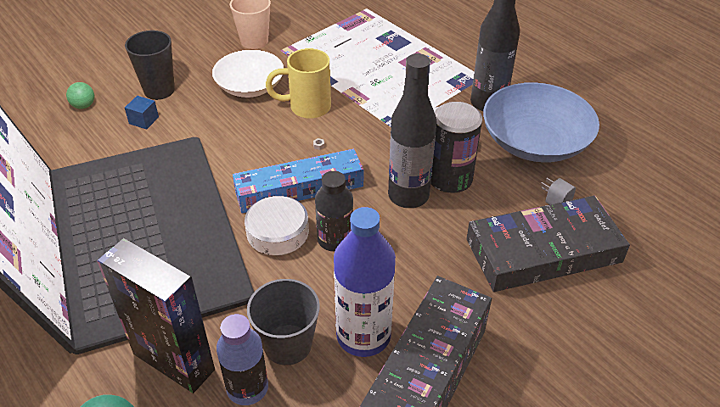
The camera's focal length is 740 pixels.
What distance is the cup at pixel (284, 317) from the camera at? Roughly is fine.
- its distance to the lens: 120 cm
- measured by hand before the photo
120 cm
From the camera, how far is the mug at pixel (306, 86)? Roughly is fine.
about 153 cm
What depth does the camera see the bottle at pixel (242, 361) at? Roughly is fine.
about 103 cm
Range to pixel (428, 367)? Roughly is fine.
about 105 cm
